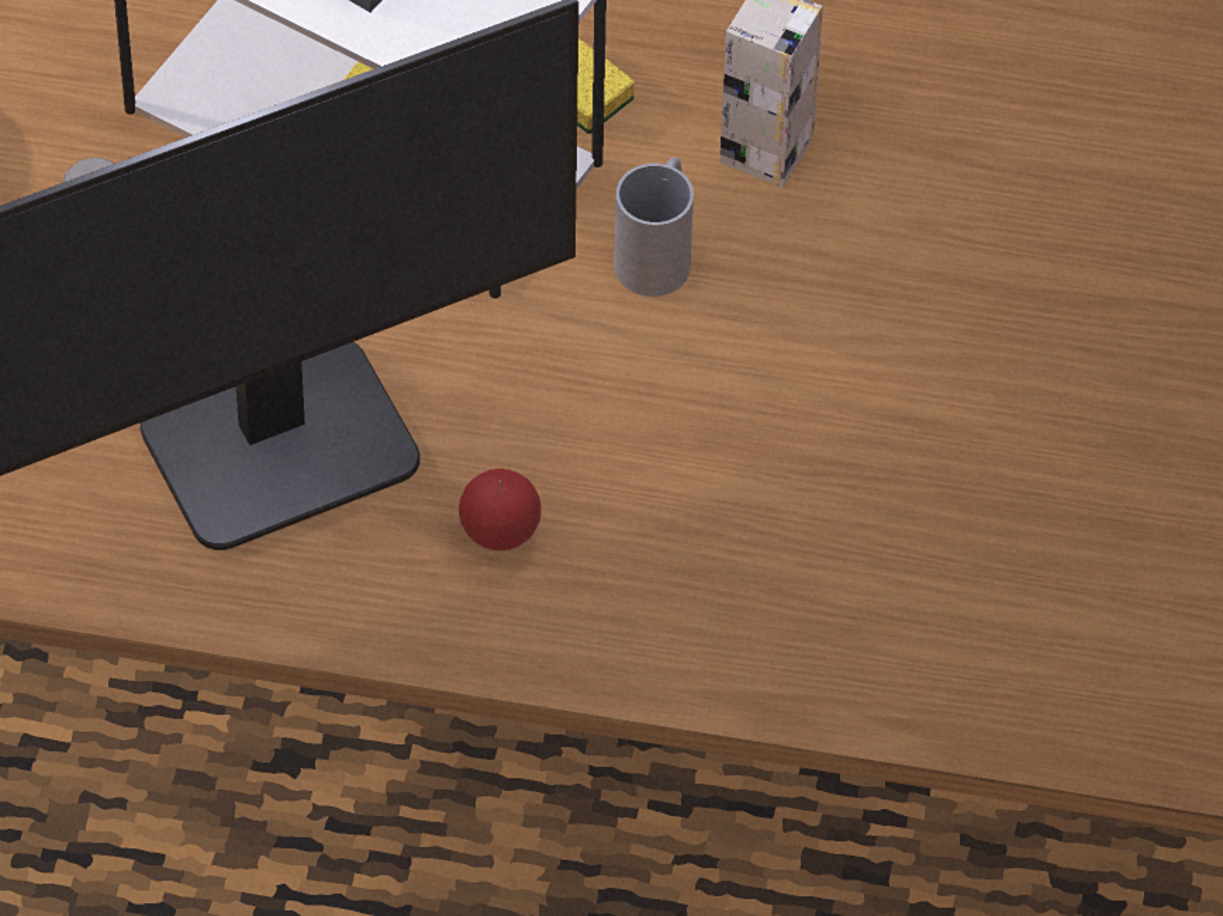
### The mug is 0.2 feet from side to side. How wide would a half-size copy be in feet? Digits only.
0.1

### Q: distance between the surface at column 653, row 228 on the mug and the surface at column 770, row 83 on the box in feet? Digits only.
0.5

